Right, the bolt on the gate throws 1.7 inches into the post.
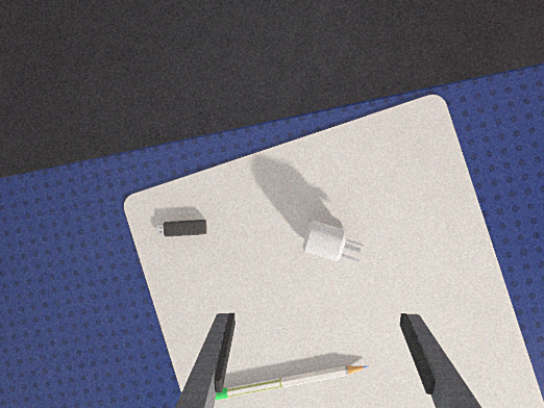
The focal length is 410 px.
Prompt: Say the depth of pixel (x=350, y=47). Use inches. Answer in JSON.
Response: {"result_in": 45.4}

